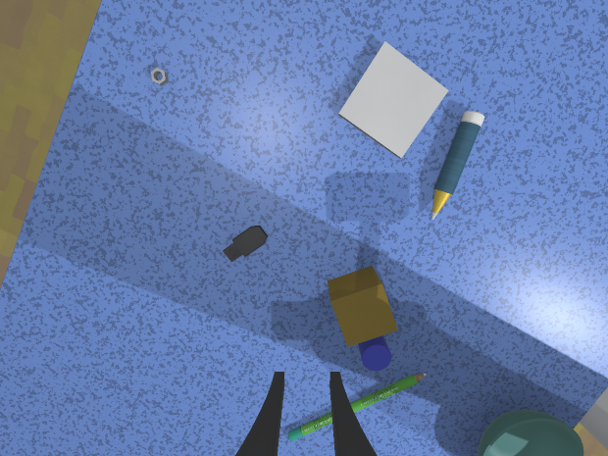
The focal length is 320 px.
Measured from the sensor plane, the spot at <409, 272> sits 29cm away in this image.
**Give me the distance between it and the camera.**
29cm

